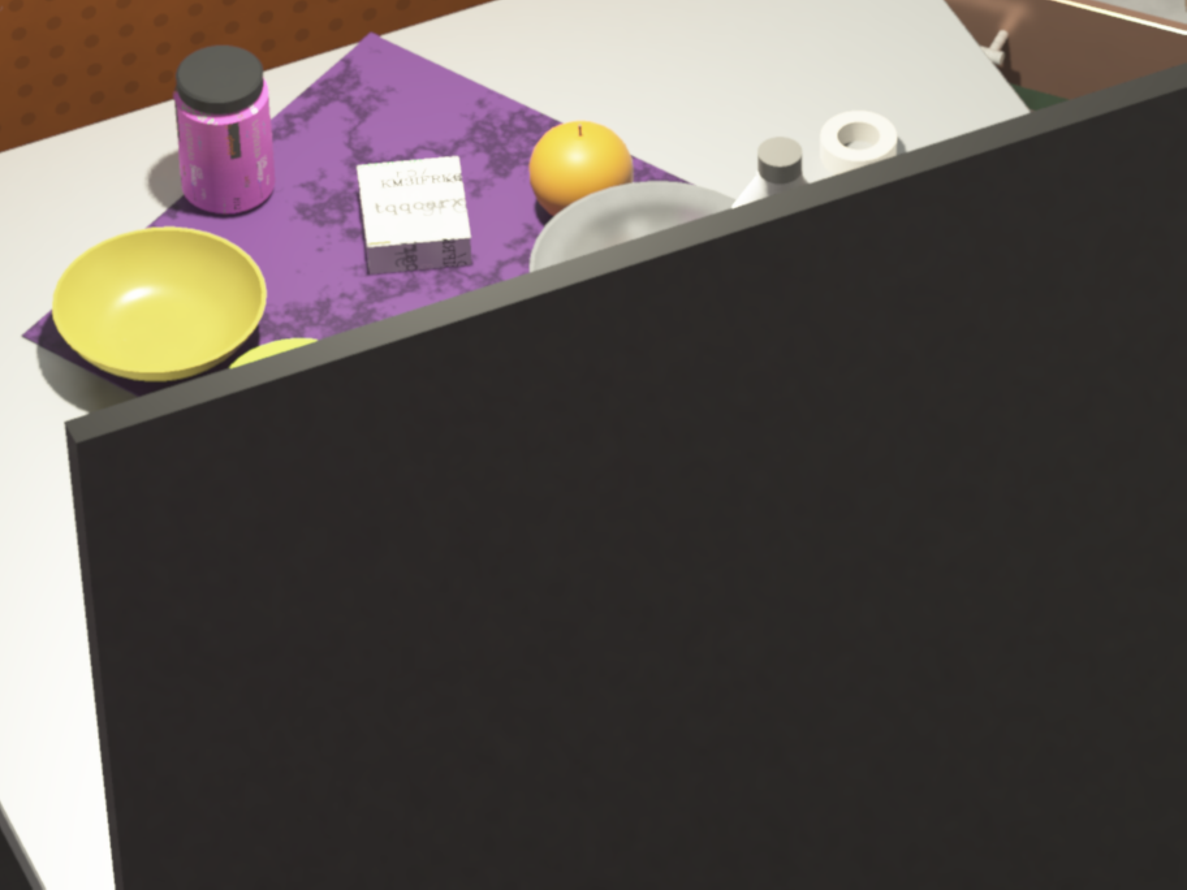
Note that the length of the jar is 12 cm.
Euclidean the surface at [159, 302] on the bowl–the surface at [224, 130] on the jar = 13 cm
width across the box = 7 cm
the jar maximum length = 12 cm
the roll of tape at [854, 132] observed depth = 464 cm
